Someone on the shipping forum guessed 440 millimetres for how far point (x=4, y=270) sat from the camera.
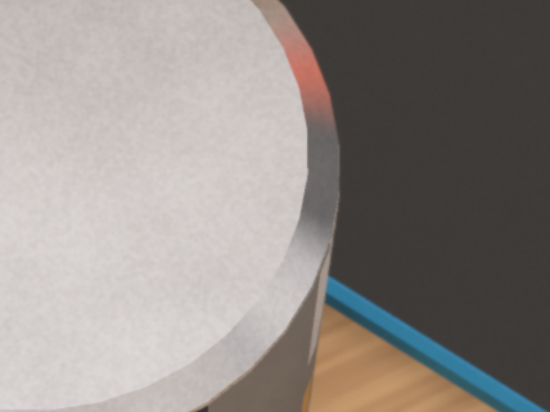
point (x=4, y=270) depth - 354 millimetres
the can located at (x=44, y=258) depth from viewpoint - 355 millimetres
